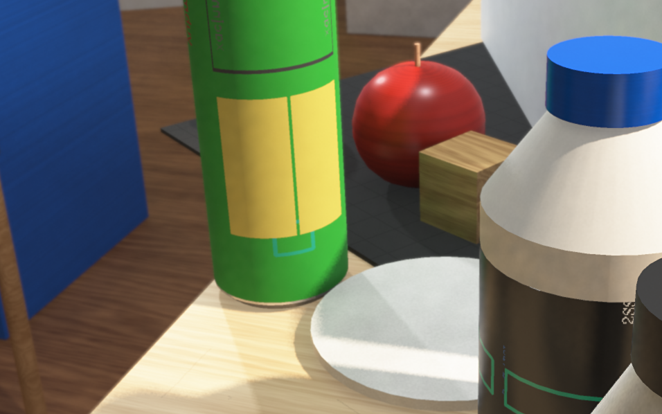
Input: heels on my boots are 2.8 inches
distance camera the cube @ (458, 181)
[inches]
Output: 16.8
